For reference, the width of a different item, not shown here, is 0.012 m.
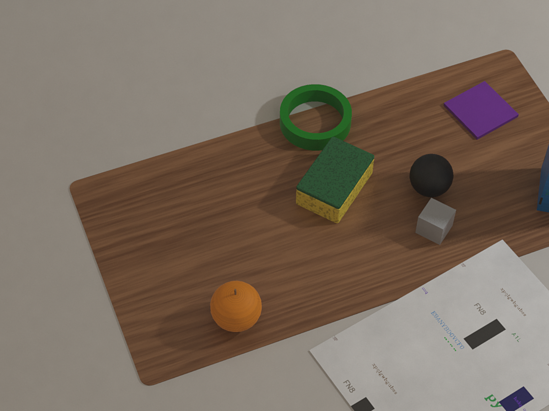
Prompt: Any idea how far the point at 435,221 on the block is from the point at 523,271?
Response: around 0.13 m

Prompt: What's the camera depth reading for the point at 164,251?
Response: around 1.5 m

